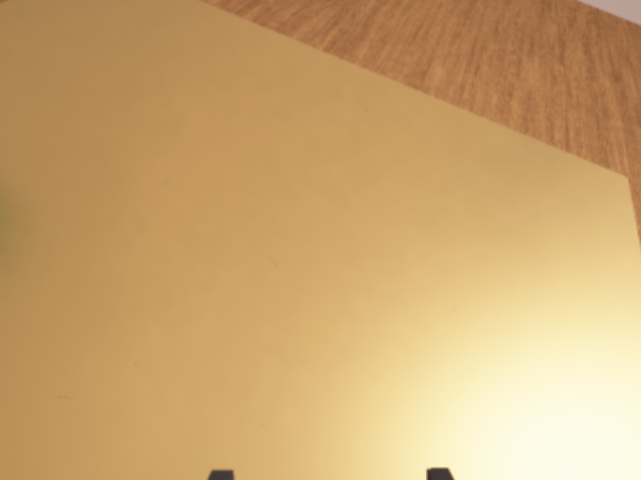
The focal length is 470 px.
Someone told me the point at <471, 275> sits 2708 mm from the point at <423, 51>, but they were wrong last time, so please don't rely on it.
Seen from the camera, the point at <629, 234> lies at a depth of 499 mm.
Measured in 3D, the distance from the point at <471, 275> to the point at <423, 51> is 2333 mm.
